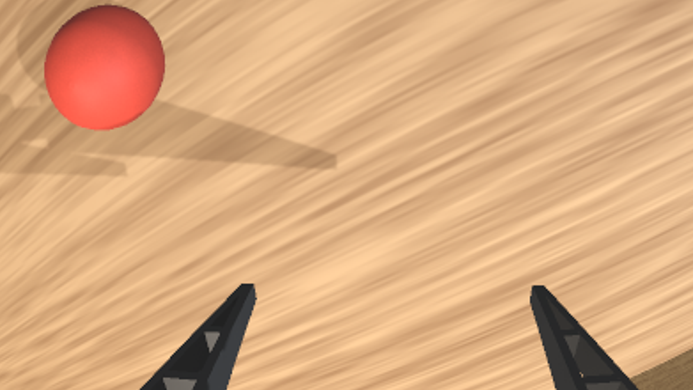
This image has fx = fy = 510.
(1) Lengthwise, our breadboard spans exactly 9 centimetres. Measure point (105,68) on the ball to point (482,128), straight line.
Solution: Just about 17.3 centimetres.
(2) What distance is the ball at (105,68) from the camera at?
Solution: Its depth is about 18.5 centimetres.
